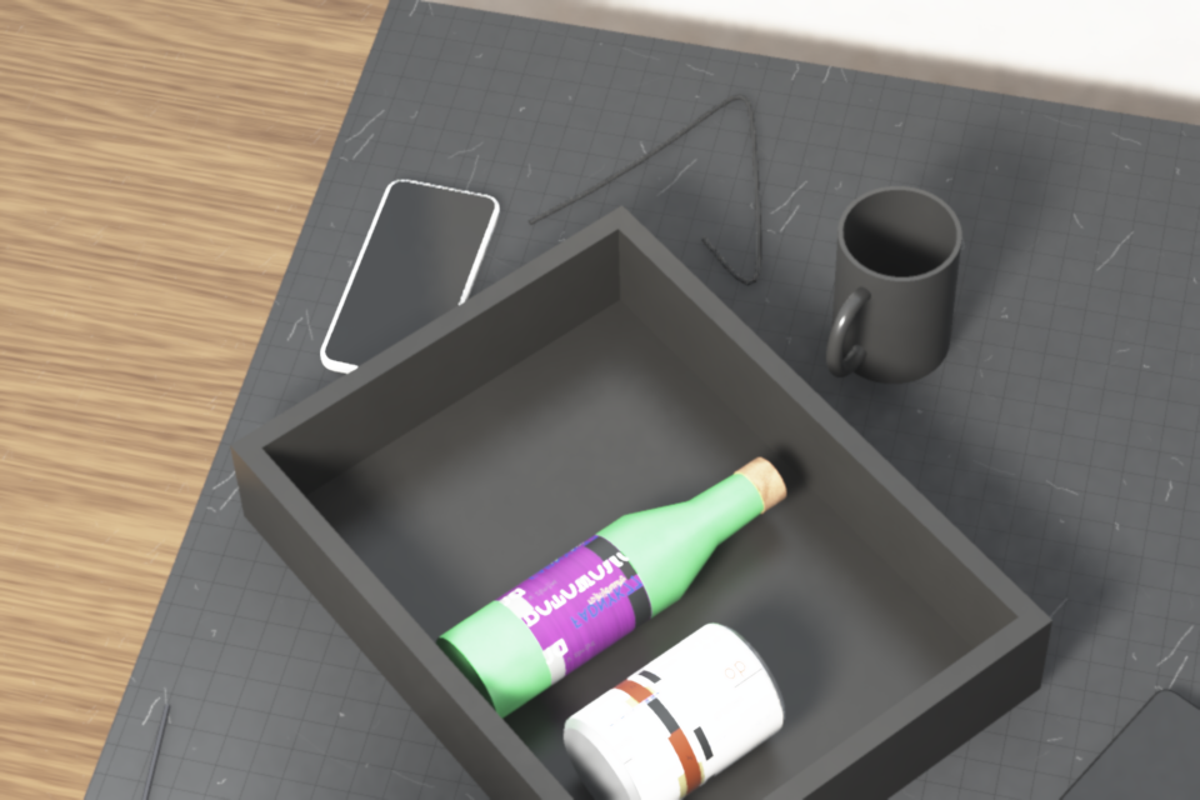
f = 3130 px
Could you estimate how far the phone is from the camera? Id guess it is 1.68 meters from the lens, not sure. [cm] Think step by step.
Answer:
Real span ≈ 7.7 cm
Endpoints: (357, 261), (460, 303)
Span in the image = √((460 - 357)² + (303 - 261)²) = 111 px
Distance = focal length · real span / span in the image = 3130 · 7.7 / 111 = 217.1 cm
